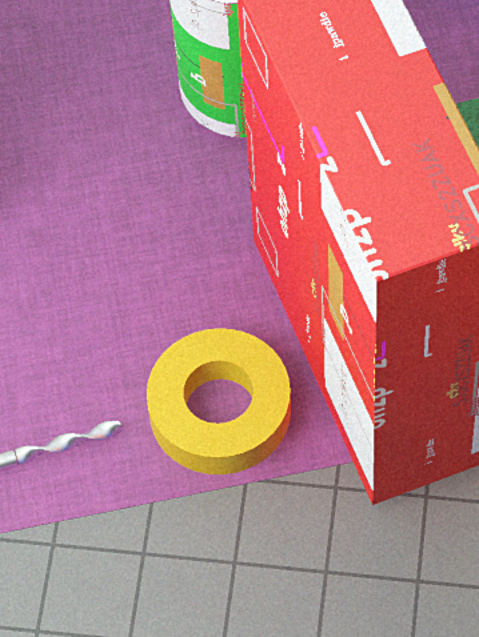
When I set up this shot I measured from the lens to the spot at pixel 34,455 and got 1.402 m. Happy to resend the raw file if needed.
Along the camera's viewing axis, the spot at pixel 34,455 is 1.402 m out.
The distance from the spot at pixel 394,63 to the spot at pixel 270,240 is 0.225 m.
